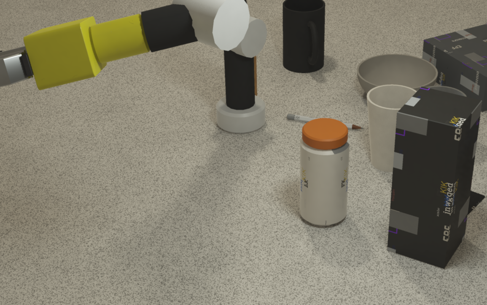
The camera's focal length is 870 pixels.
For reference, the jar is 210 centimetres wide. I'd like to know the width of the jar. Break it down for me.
210 centimetres can't be right, so I'll go by the picture.
Distance ≈ 110.6 cm
Edges: (299, 171), (348, 172)
Size in pixels = √((348 - 299)² + (172 - 171)²) = 49 px
True size = distance × size in pixels / focal length = 110.6 × 49 / 870 = 6.2 cm
